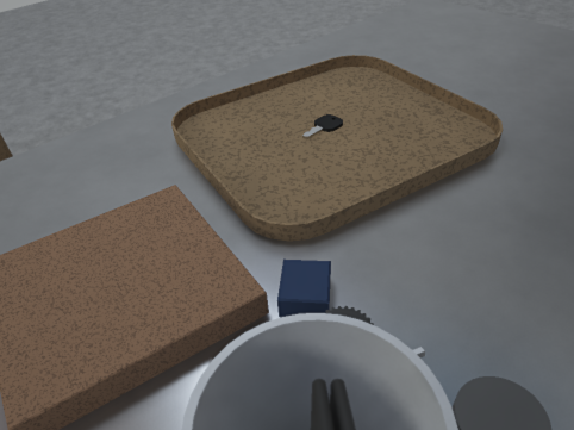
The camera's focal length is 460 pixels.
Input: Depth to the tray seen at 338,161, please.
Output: Approximately 41.1 centimeters
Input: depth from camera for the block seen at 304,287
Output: Approximately 28 centimeters
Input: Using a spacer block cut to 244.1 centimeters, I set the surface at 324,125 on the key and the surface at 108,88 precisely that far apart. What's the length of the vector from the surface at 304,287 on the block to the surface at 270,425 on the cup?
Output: Approximately 11 centimeters
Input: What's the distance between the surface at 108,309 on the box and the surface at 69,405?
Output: Approximately 6 centimeters
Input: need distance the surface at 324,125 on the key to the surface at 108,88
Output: 244.1 centimeters
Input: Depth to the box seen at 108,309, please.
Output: Approximately 27.7 centimeters
